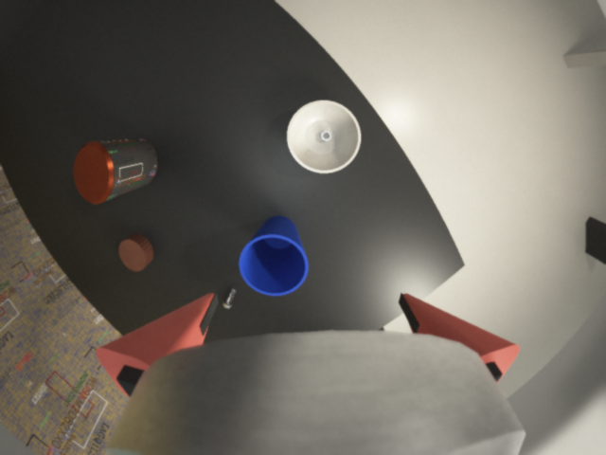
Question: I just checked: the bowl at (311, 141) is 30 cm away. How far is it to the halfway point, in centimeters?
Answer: It works out to 15 cm.

